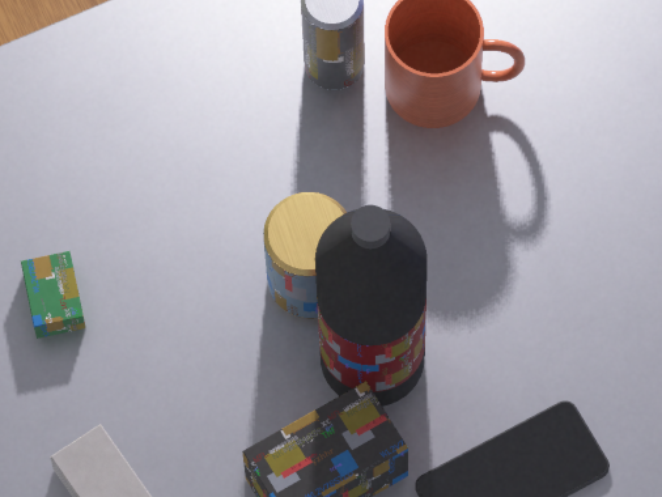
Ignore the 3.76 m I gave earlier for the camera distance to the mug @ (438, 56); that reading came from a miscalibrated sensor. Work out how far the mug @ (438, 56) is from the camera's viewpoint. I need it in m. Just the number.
3.14

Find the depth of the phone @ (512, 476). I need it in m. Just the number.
3

